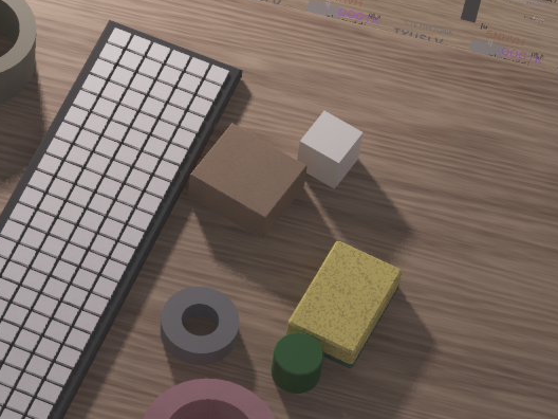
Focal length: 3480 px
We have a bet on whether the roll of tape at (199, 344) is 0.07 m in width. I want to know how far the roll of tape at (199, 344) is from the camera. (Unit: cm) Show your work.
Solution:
Real size ~ 6.6 cm
Edge pixels: (160, 321), (238, 330)
Apparent size = sqrt((238 - 160)**2 + (330 - 321)**2) = 79 px
Distance from the camera = focal length * real size / apparent size = 3480 * 6.6 / 79 = 290.7 cm
